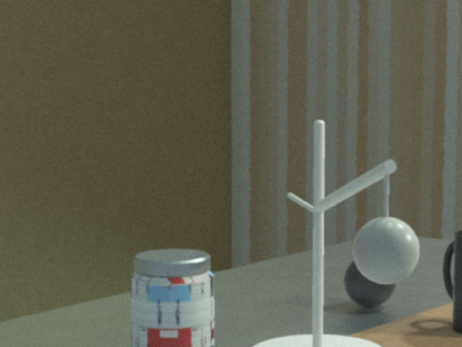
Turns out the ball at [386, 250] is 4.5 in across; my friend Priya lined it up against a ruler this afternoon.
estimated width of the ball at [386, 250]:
4.5 in.
